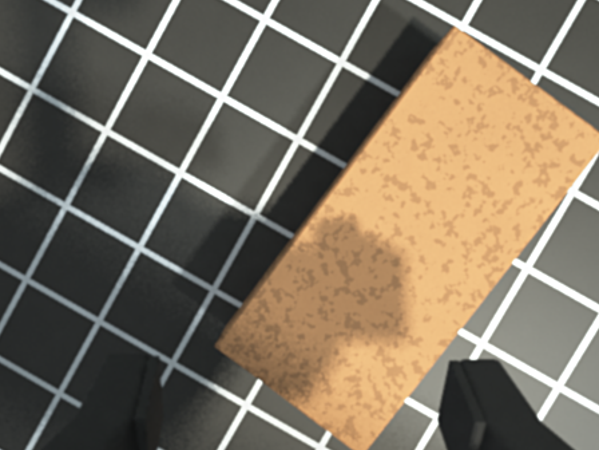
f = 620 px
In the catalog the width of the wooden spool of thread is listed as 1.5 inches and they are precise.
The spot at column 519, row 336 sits 9 inches from the camera.
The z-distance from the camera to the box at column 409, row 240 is 8 inches.
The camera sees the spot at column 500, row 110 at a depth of 8 inches.
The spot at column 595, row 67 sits 9 inches from the camera.
